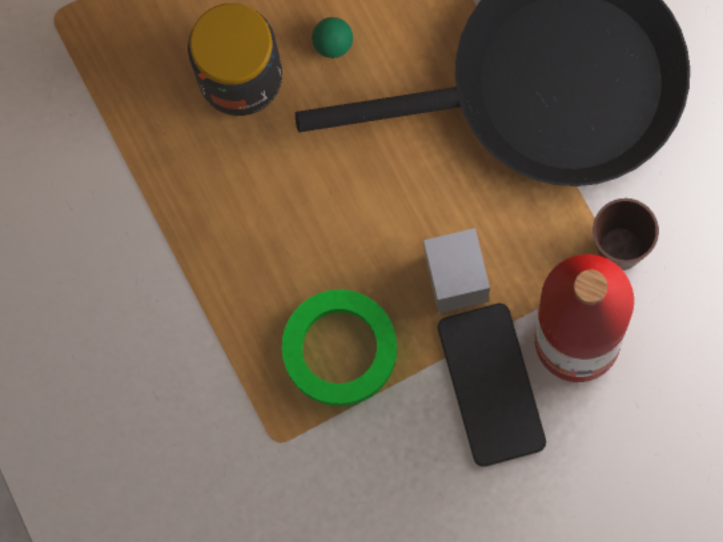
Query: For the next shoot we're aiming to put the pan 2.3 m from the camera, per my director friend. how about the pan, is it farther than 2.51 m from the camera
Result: Yes
